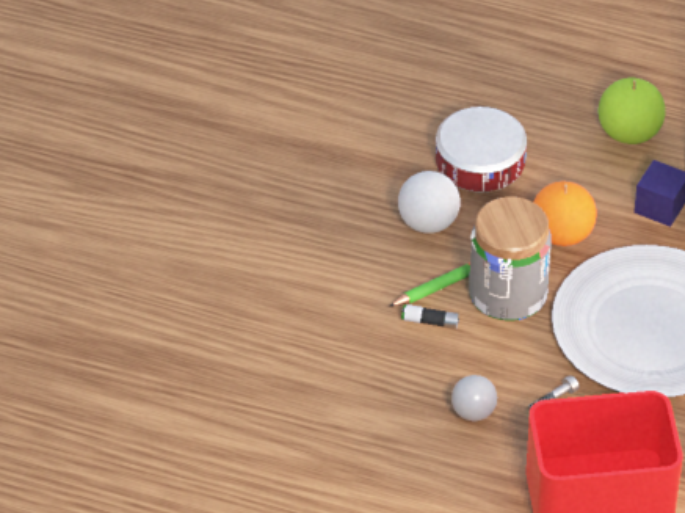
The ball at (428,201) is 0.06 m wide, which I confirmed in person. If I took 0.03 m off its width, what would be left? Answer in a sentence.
That comes to 0.03 m.
